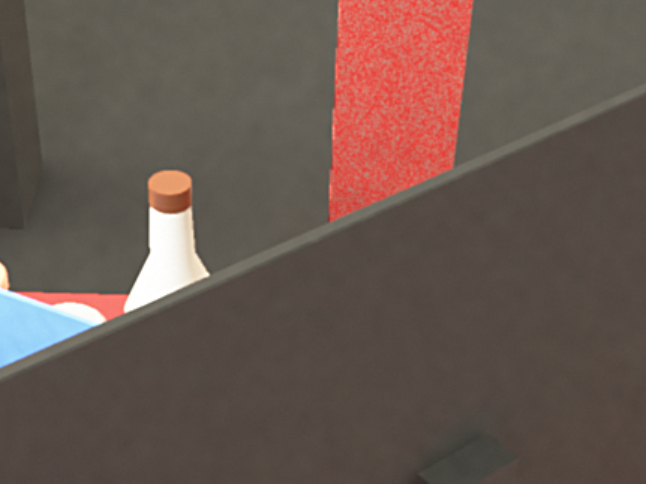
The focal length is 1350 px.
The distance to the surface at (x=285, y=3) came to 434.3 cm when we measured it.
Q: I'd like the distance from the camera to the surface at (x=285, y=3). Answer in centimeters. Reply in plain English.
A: That's given as 434.3 cm.
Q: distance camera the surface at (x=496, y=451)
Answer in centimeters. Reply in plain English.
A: 90.4 cm from the camera.
